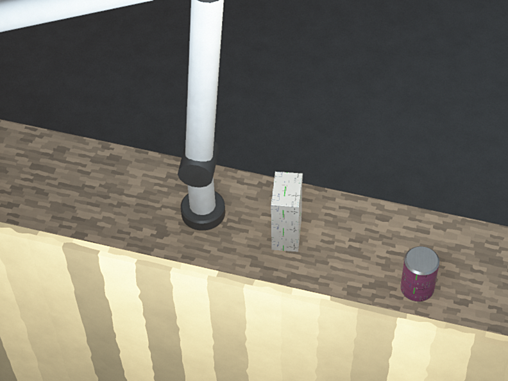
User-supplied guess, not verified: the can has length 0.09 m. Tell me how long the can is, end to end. close to 0.12 m
